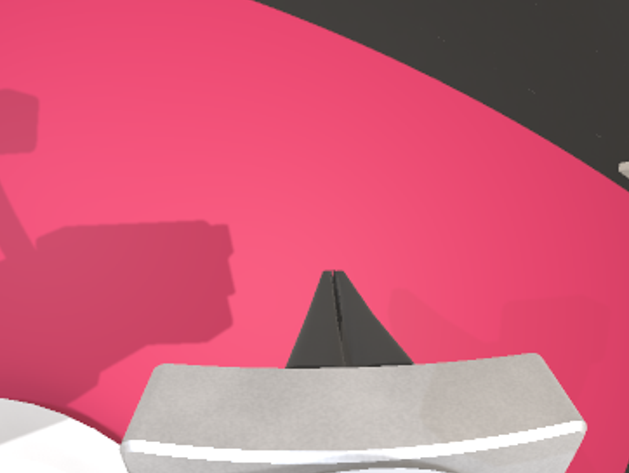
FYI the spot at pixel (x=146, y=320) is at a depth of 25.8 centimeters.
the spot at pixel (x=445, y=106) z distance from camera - 32.9 centimeters
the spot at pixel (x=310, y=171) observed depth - 29.3 centimeters
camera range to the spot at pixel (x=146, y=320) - 25.8 centimeters
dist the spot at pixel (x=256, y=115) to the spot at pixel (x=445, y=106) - 15.2 centimeters
